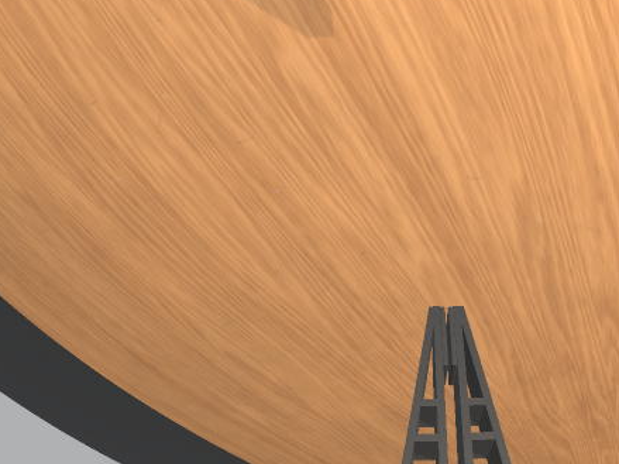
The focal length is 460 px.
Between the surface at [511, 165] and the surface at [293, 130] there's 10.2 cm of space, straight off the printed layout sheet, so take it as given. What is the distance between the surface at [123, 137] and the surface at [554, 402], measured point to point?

39.6 cm.

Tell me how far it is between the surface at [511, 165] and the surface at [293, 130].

10.2 cm.

